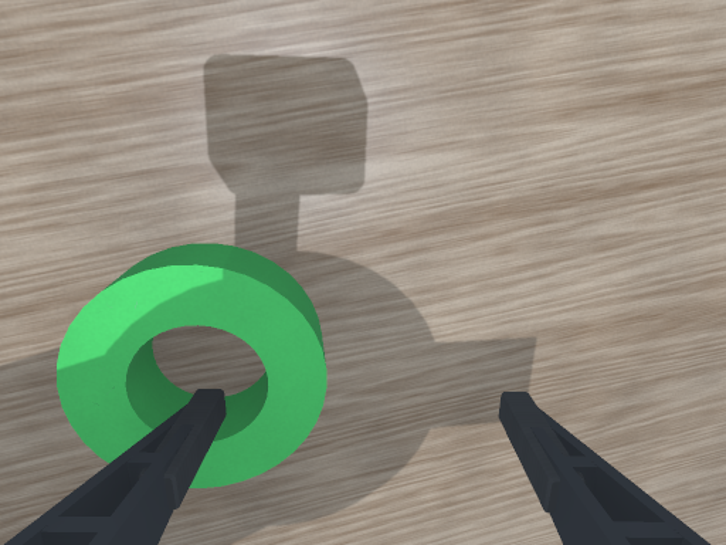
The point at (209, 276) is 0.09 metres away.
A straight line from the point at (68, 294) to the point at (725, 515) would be 0.254 metres long.
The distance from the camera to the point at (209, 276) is 0.09 metres.
